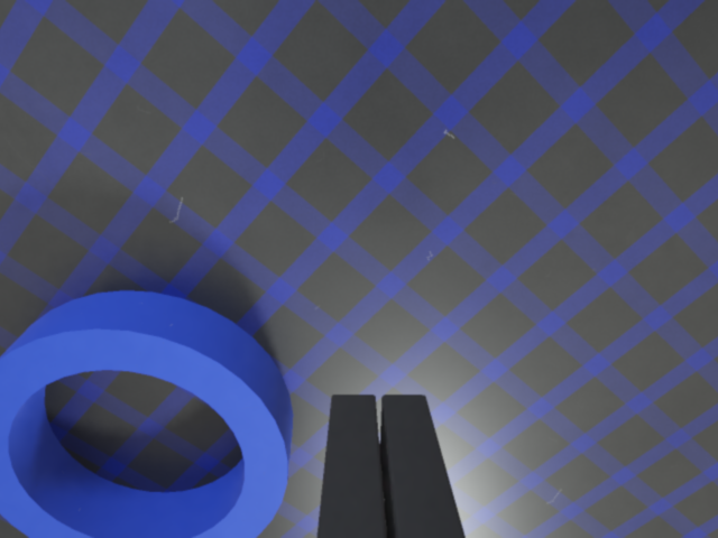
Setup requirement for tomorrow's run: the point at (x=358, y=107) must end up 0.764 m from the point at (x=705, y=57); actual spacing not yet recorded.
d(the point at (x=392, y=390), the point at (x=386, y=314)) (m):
0.032
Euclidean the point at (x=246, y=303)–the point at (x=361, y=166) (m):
0.059
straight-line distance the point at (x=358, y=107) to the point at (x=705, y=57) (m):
0.096
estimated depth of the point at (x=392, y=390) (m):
0.198
